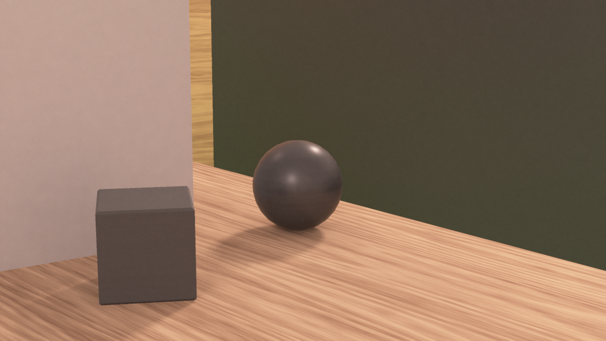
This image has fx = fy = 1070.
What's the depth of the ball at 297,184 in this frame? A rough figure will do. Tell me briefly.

Looks like 0.57 m.

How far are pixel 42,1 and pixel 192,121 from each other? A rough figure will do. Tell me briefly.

About 2.75 m apart.

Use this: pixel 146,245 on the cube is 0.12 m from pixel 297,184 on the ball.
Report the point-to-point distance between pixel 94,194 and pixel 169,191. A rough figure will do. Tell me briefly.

Straight line: 0.06 m.

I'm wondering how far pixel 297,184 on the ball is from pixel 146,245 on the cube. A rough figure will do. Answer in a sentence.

That's given as 0.12 m.

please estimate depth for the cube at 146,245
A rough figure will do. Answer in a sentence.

The camera is 0.48 m from the cube at 146,245.

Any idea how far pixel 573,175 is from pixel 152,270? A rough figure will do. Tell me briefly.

Straight line: 0.58 m.

